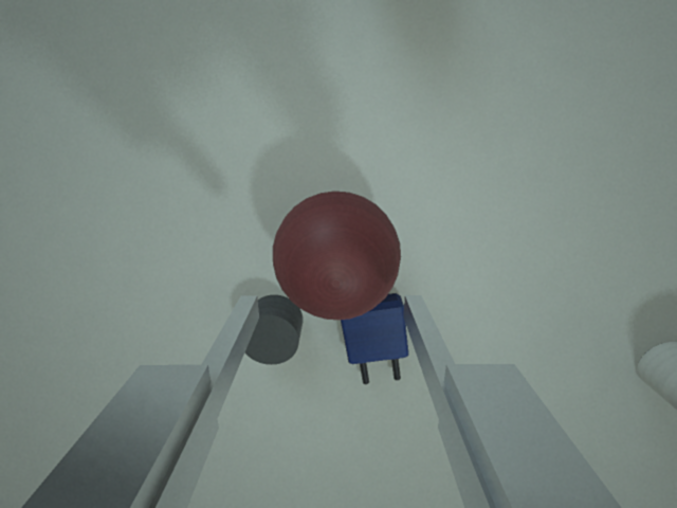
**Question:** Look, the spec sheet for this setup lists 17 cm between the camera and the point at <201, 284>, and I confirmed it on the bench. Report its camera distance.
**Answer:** 17 cm

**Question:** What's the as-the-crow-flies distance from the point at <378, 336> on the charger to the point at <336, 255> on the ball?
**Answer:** roughly 7.1 cm

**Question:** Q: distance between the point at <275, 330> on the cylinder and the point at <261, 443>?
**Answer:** roughly 10.1 cm

